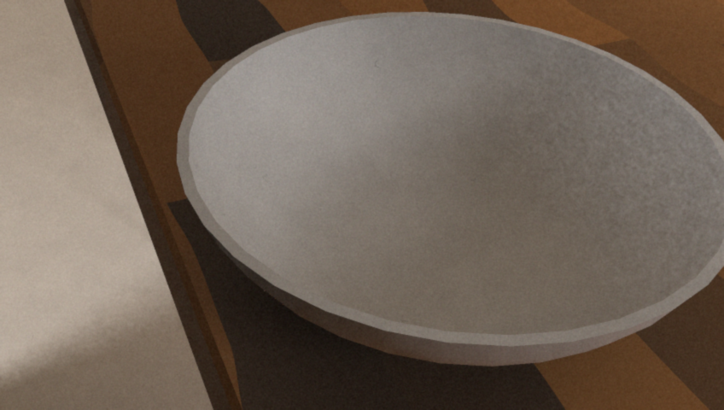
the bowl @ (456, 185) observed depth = 26.7 cm
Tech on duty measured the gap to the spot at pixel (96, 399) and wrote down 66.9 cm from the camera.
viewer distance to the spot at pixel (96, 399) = 66.9 cm
